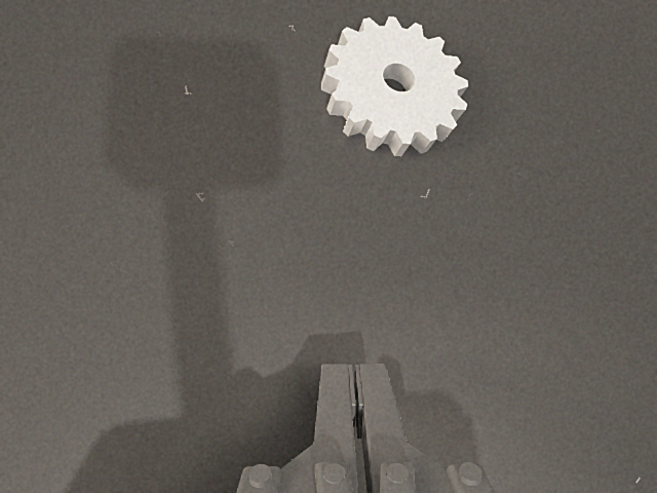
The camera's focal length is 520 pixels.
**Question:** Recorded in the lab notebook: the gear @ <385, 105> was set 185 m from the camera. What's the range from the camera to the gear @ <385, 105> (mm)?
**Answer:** Roughly 185 mm. The 185 m figure must have the wrong number or unit.

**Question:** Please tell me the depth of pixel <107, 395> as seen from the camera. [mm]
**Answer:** 145 mm

